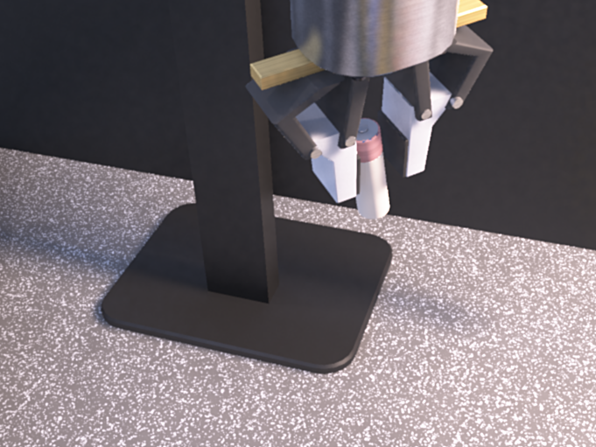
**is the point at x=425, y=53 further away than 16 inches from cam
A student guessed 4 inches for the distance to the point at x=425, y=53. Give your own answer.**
nope

